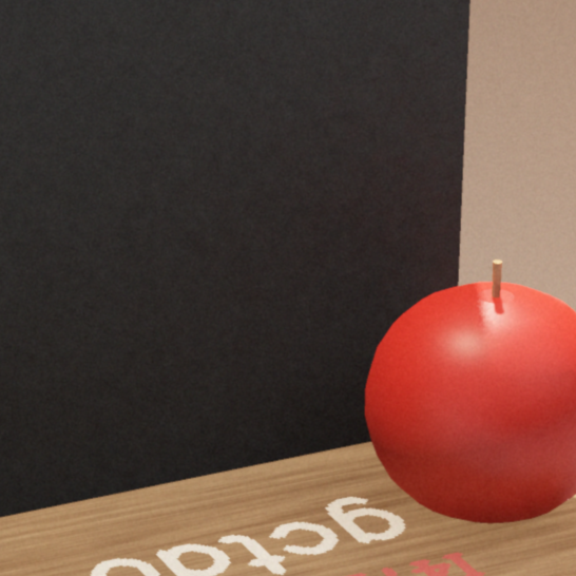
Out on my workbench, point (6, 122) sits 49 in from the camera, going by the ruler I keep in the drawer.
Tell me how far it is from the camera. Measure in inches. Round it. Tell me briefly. From what you told me, 49 in.
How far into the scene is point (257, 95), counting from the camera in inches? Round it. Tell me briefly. The depth is 51 in.
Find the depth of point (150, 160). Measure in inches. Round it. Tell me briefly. 50 in.
